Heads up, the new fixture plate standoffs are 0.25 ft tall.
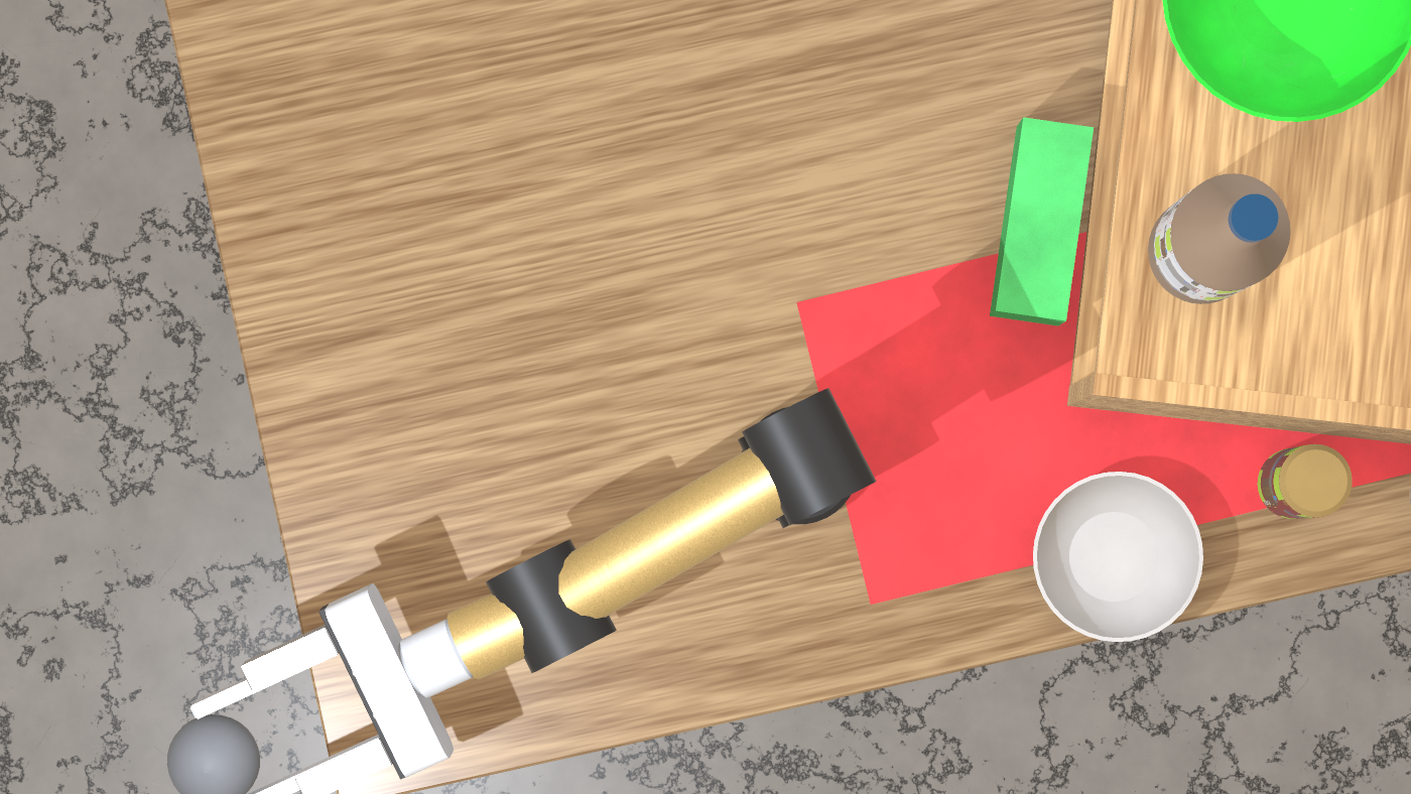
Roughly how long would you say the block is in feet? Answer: 0.5 ft
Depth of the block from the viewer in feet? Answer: 10.7 ft
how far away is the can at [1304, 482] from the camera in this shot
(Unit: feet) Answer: 10.5 ft
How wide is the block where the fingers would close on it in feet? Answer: 0.2 ft
